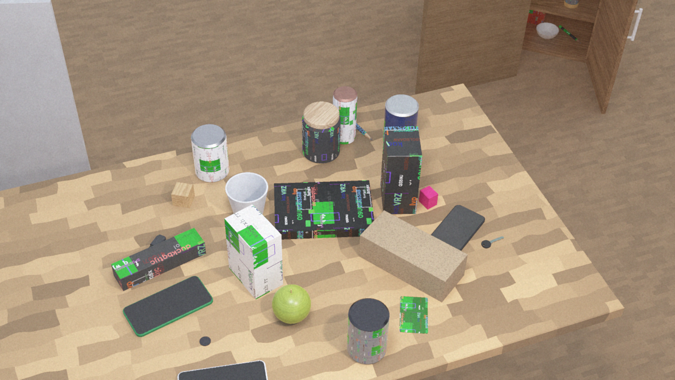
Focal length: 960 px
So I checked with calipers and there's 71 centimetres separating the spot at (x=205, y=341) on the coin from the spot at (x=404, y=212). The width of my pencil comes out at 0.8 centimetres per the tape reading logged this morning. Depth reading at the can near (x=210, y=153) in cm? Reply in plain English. The camera is 281 centimetres from the can near (x=210, y=153).
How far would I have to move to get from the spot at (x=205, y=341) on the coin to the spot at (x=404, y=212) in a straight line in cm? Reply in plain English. The answer is 71 centimetres.
